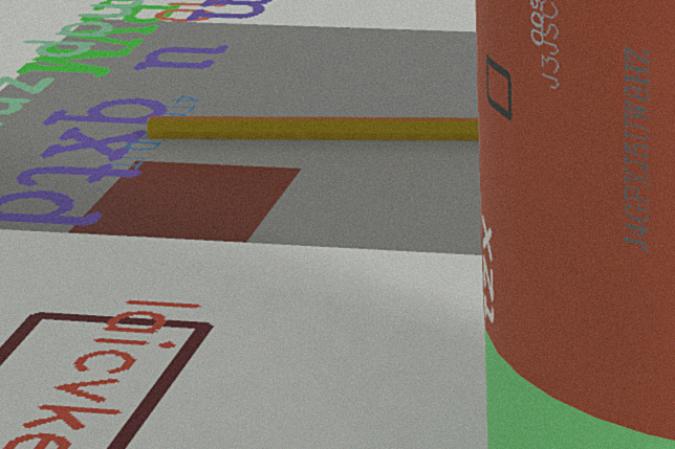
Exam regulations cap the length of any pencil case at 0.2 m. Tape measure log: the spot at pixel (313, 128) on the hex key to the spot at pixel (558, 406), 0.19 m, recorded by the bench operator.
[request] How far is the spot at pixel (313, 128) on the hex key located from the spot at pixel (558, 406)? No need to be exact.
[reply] 0.19 m
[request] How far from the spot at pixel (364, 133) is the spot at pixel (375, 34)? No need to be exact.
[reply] 0.07 m
